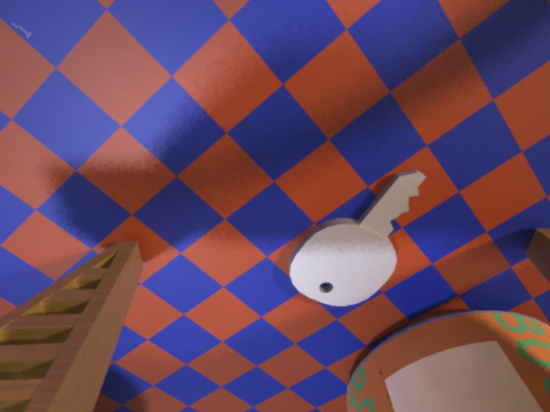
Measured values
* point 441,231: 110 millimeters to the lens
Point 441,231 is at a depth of 110 millimeters.
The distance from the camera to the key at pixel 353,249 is 108 millimeters.
